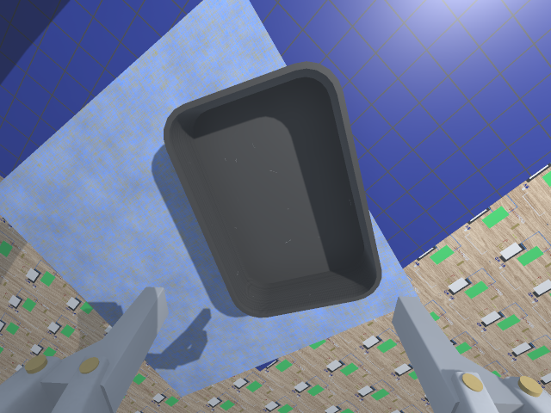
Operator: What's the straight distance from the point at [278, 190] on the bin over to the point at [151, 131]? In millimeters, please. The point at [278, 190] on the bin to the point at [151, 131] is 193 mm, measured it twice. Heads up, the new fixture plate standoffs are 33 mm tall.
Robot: 193 mm
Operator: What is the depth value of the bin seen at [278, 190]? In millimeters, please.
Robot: 375 mm
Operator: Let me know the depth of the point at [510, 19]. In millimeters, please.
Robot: 289 mm
